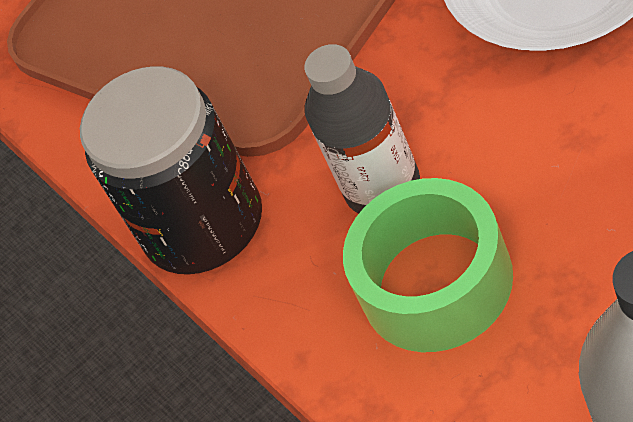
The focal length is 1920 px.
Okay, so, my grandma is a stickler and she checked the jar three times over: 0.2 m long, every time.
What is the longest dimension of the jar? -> 0.2 m
